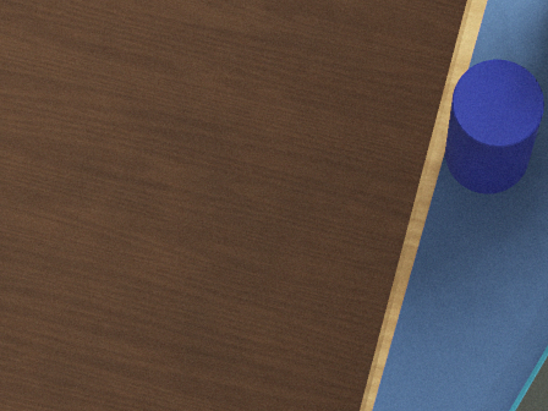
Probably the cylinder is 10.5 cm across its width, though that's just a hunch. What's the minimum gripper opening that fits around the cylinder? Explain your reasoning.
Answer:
Depth ≈ 70.4 cm
Edges: (449, 118), (535, 135)
Apparent size = sqrt((535 - 449)^2 + (135 - 118)^2) = 88 px
Focal length ≈ 1930 px
Physical size = depth * apparent size / focal length = 70.4 * 88 / 1930 = 3.2 cm
